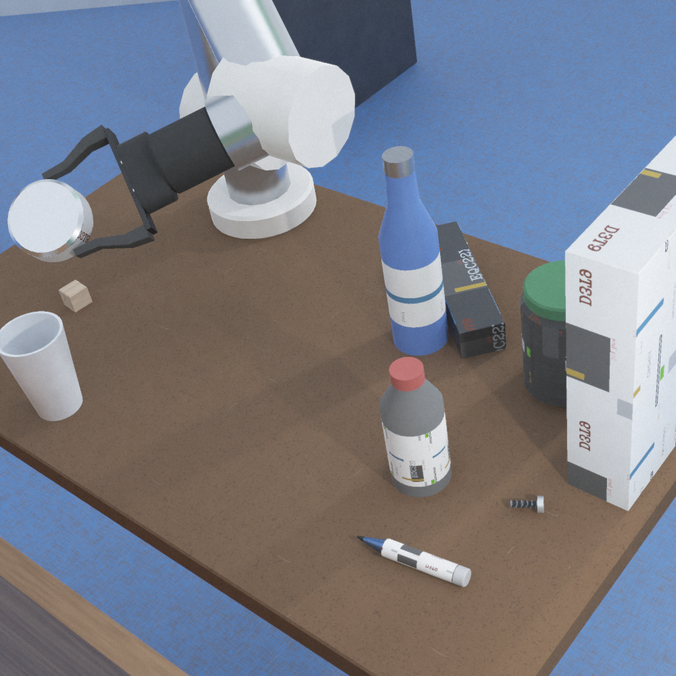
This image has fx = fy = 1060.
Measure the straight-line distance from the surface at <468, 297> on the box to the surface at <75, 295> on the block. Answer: Approximately 47.4 cm.
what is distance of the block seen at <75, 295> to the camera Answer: It's 127.4 cm away.
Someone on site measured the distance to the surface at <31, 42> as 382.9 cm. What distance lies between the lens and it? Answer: The camera is 382.9 cm from the surface at <31, 42>.
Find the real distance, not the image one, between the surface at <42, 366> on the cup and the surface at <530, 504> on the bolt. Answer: It comes to 51.8 cm.
